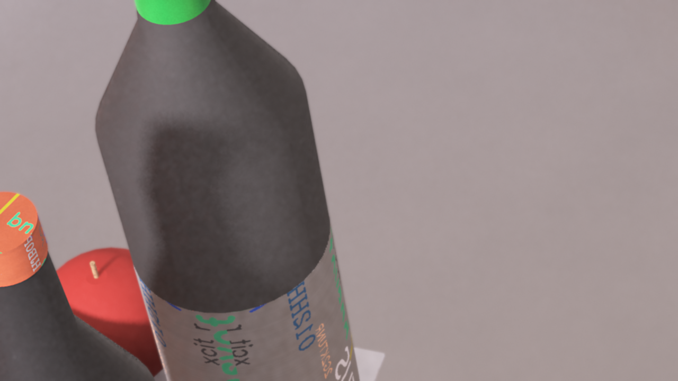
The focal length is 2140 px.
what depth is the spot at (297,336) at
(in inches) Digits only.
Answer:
36.6
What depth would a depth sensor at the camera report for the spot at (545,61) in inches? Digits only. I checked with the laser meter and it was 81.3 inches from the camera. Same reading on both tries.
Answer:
81.3
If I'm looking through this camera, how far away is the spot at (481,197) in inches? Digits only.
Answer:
77
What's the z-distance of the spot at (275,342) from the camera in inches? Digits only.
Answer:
36.4
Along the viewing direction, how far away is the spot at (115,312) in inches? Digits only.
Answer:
40.8
